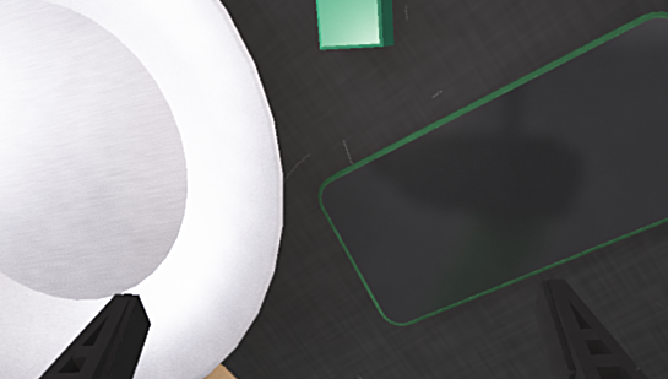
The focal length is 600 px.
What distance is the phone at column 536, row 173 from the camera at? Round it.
roughly 24cm
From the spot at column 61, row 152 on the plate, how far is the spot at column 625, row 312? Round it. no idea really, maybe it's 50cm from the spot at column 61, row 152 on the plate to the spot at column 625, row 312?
roughly 27cm
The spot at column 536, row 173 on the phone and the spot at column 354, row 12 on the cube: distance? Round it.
roughly 9cm
